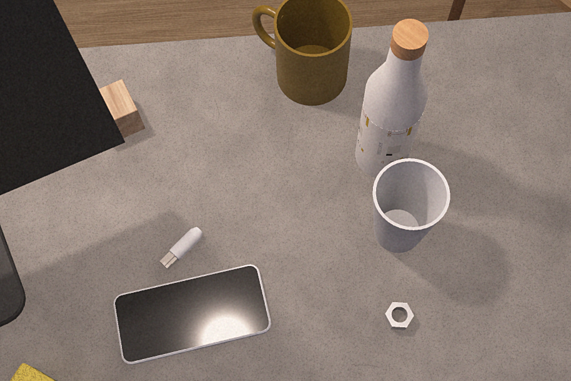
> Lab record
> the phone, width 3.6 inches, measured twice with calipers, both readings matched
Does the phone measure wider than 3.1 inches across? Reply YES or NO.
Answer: YES
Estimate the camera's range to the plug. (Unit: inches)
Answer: 36.8
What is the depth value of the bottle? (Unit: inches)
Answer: 31.8
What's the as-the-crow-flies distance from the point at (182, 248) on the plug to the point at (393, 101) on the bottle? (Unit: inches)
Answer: 13
